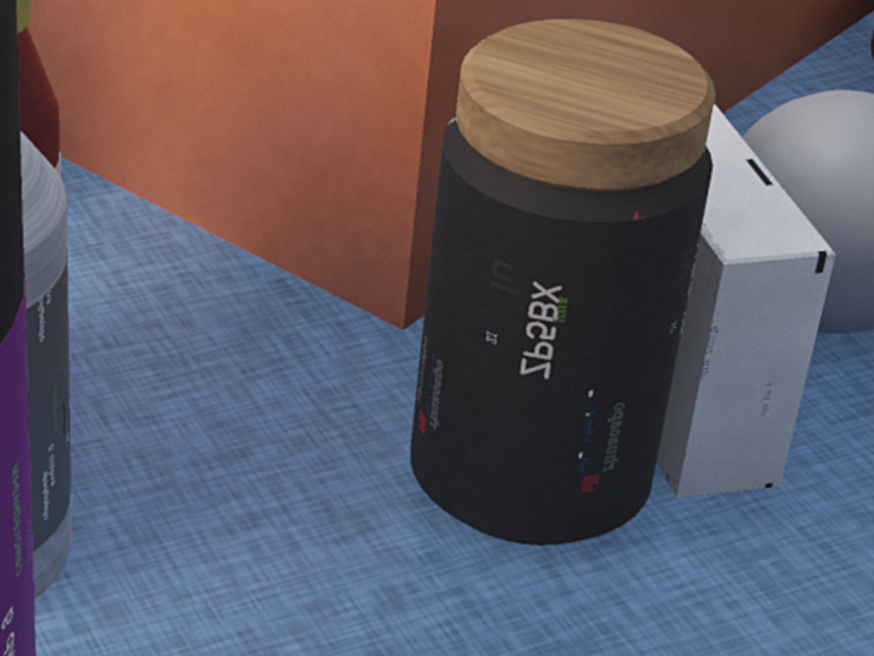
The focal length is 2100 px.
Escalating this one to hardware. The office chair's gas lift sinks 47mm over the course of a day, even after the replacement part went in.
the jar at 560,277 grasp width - 58mm
